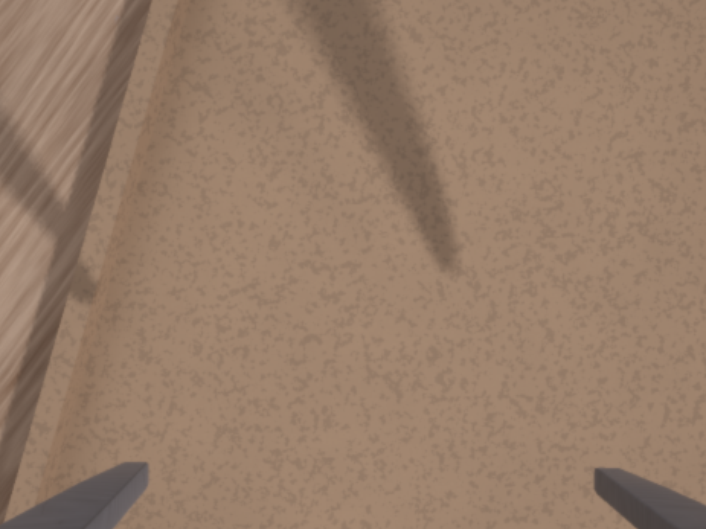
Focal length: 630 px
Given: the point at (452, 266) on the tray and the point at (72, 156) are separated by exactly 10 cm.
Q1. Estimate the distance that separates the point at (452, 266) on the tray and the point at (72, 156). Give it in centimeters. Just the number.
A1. 10

